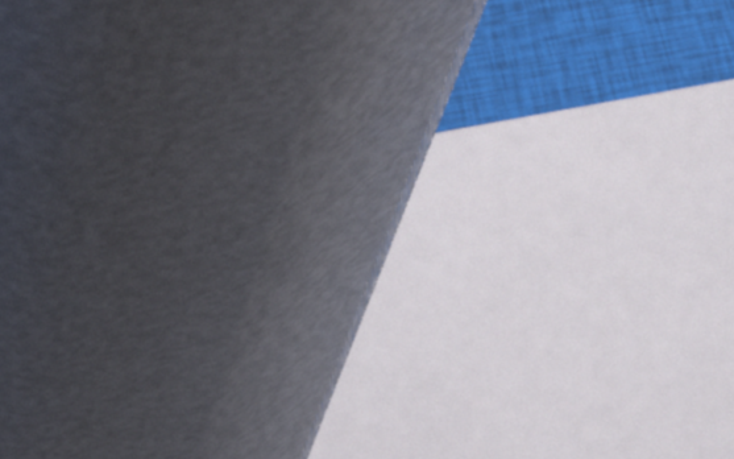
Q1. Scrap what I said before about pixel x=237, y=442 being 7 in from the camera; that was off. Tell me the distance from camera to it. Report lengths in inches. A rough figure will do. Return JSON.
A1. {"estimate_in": 8}

